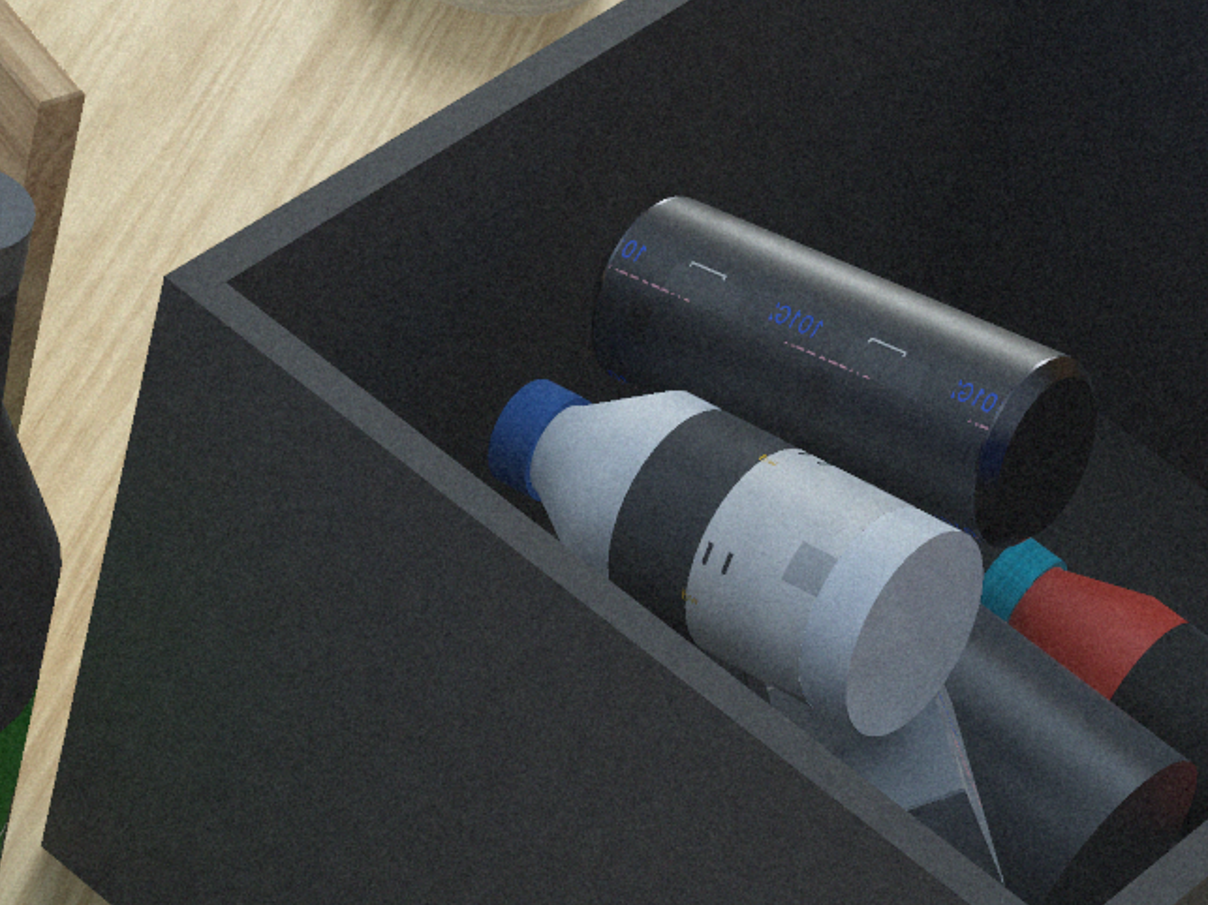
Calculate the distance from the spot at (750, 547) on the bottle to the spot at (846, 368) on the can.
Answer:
It comes to 0.06 m.
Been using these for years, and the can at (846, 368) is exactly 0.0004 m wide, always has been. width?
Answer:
That 0.0004 m doesn't fit this picture. I'd estimate 0.05 m.
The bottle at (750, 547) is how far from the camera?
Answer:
Roughly 1.52 m from the viewpoint.
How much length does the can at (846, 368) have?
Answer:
That's around 0.14 m.
